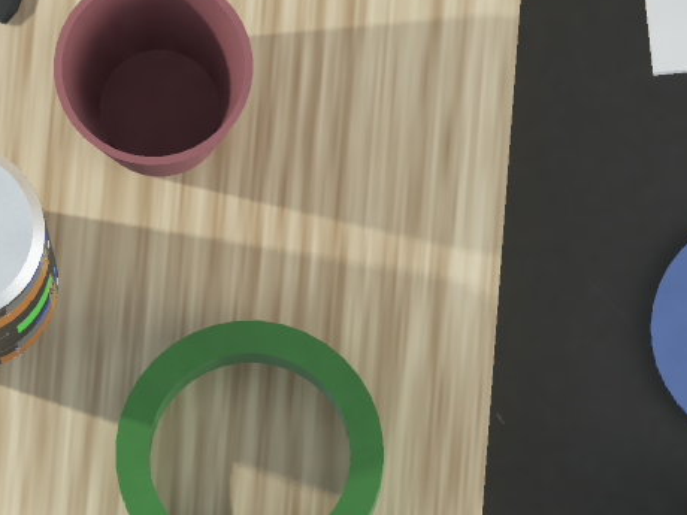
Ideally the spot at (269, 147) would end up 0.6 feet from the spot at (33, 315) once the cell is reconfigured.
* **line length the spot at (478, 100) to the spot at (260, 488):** 0.6 feet
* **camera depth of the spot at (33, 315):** 8 feet
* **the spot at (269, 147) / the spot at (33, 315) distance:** 0.4 feet
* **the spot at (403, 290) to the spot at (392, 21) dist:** 0.3 feet
